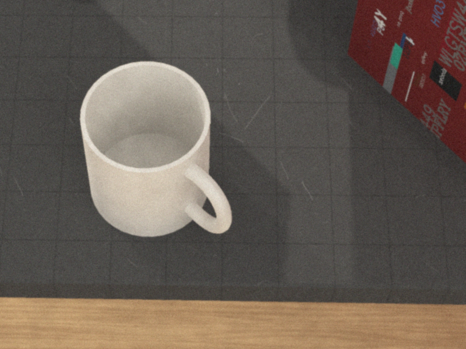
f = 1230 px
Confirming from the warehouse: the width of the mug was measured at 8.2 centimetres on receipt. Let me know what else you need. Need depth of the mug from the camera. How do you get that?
True size: about 8.2 cm (given)
Endpoints: (87, 166), (208, 141)
Apparent size = sqrt((208 - 87)^2 + (166 - 141)^2) = 124 px
Distance from the camera = focal length * true size / apparent size = 1230 * 8.2 / 124 = 81.3 cm
